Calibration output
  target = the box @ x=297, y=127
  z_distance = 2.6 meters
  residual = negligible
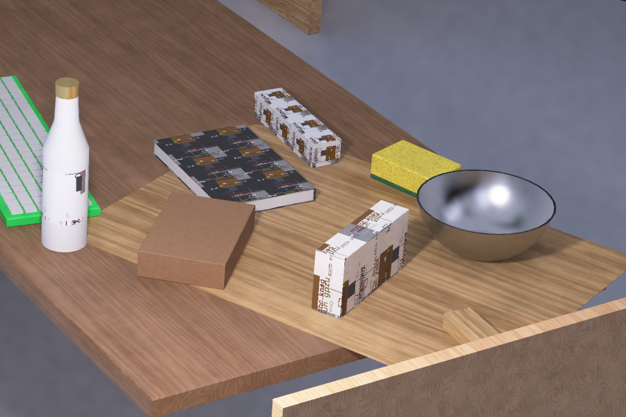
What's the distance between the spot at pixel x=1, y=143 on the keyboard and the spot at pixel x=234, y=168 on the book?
roughly 0.25 meters
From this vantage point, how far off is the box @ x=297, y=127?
2.6 meters
